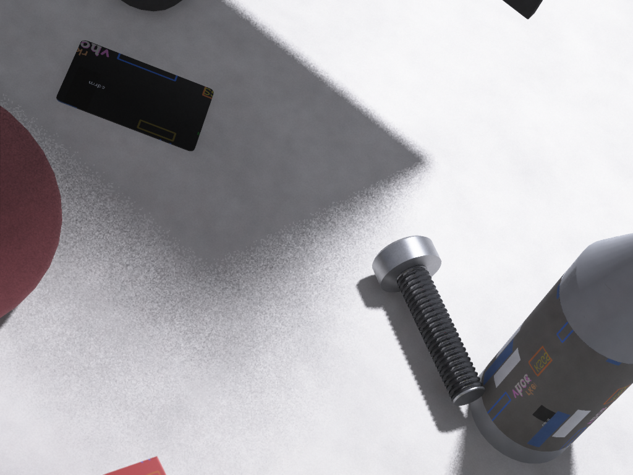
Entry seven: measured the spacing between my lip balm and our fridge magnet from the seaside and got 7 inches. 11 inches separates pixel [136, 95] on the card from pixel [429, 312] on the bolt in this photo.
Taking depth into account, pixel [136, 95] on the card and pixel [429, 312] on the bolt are 11 inches apart.
